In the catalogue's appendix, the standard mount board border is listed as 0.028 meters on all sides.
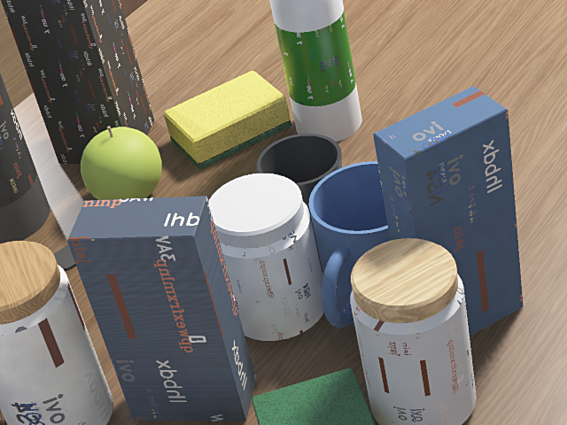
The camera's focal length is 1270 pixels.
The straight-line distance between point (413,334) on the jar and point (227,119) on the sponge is 0.4 meters.
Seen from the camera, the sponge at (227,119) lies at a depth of 1.12 meters.
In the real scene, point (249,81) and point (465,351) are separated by 0.433 meters, point to point.
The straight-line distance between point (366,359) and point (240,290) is 0.13 meters.
